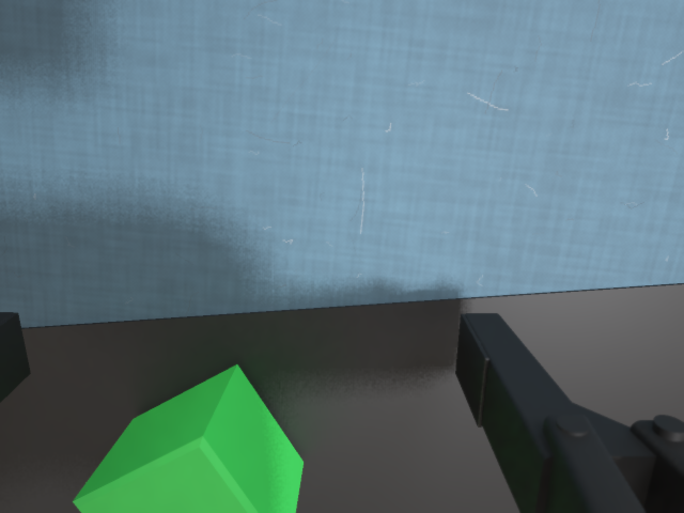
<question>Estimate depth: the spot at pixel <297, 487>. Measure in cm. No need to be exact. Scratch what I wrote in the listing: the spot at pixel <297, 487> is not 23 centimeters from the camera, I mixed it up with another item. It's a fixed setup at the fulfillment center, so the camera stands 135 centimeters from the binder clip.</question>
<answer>14 centimeters.</answer>
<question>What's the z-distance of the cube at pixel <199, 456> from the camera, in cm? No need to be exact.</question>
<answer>11 centimeters.</answer>
